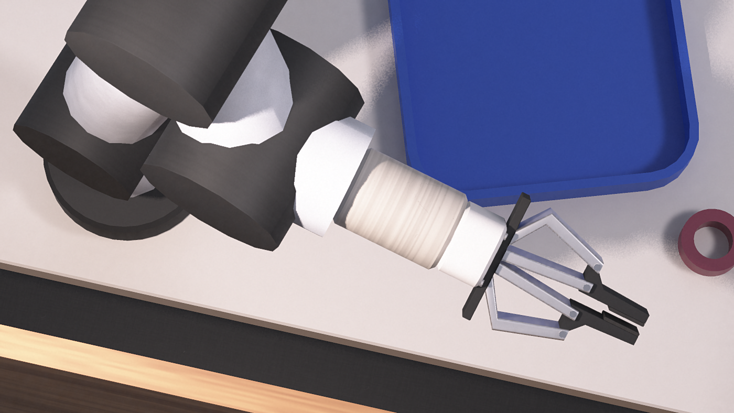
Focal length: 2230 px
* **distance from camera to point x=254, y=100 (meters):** 1.38
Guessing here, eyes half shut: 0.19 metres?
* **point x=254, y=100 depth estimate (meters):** 1.38
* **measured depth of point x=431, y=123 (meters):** 1.87
